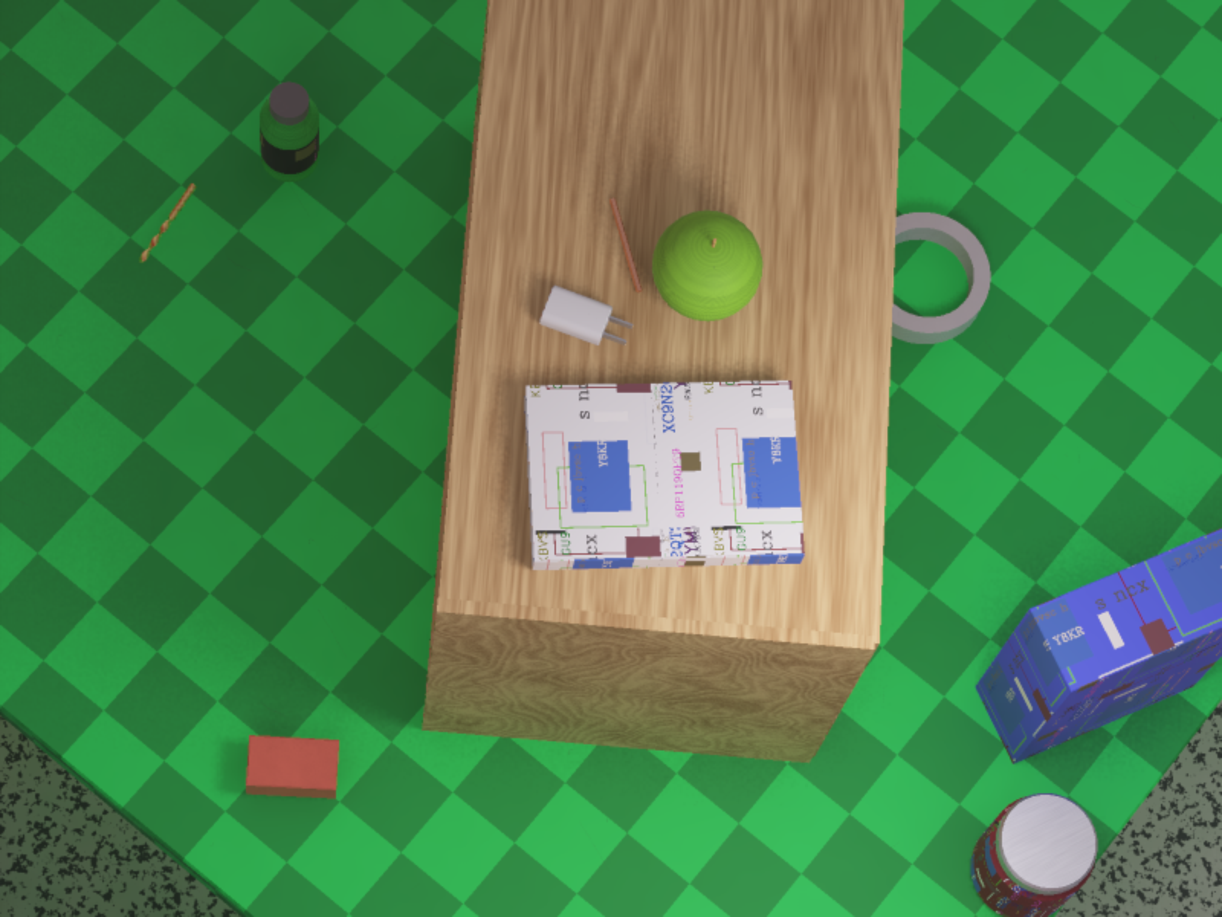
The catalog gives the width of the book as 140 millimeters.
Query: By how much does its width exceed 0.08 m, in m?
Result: 0.06 m
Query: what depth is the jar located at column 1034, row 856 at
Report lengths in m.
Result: 2.64 m
